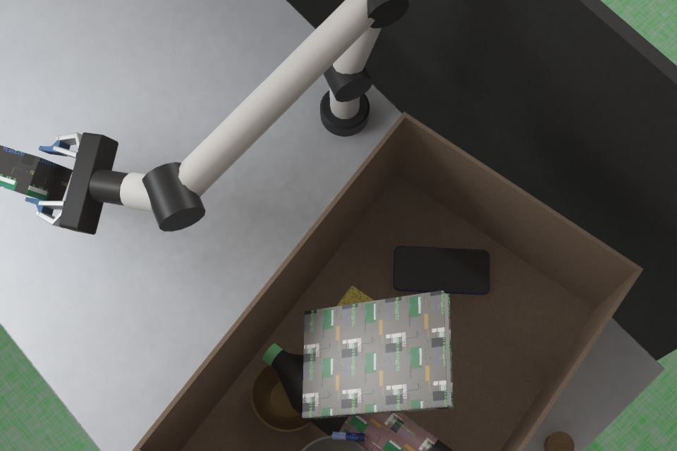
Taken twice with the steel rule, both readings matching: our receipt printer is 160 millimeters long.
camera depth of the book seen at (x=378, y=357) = 1192 millimeters
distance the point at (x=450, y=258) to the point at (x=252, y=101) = 447 millimeters
